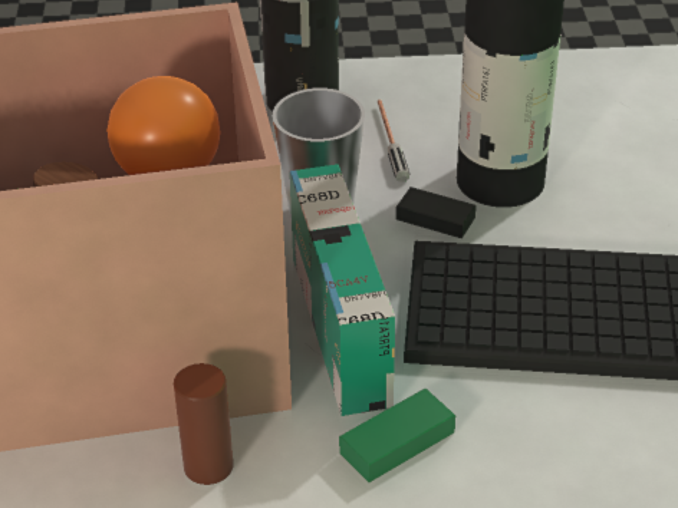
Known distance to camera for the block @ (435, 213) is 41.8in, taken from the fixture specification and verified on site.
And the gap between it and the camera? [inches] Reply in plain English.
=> The stated value is 41.8in.
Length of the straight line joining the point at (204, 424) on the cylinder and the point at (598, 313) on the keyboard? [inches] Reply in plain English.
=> 11.6in
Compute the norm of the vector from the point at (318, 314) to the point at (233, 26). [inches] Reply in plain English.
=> Straight line: 7.9in.
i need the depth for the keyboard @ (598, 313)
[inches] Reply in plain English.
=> 38.4in from the camera.
